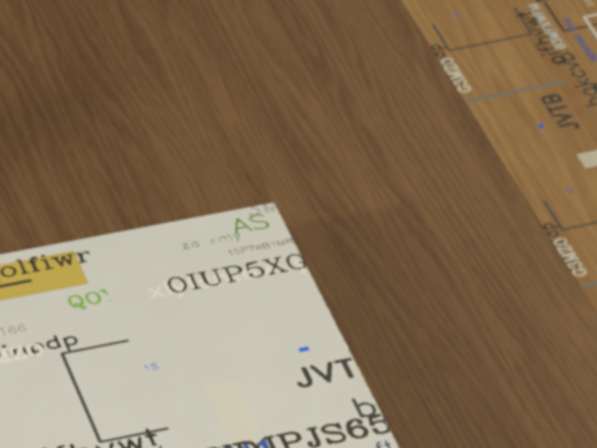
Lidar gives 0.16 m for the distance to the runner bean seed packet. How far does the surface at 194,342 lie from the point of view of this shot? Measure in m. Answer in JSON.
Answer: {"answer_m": 1.74}
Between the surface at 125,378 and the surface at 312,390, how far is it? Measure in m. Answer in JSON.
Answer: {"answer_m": 0.08}
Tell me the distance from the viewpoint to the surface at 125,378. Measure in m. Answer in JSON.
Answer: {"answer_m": 1.72}
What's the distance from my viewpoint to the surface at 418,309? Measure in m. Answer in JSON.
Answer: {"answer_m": 1.84}
